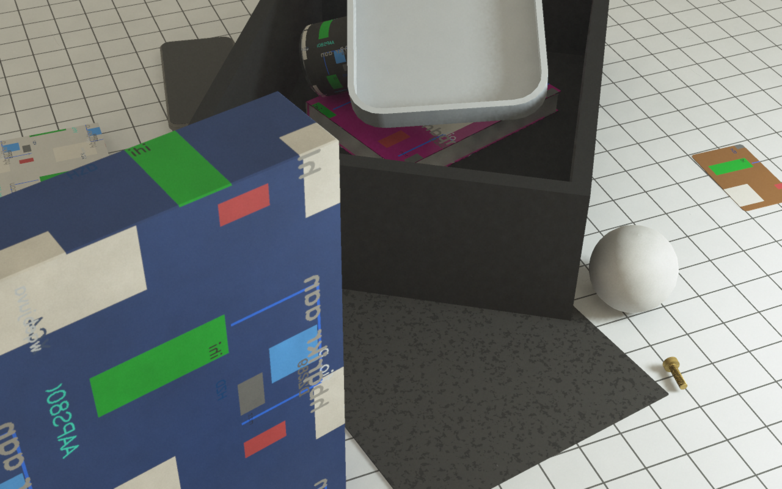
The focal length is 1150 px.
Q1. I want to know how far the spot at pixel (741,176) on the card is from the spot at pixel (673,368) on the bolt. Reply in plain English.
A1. 26.3 cm

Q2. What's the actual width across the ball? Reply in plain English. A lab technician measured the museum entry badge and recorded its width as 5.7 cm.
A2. 6.5 cm, roughly.

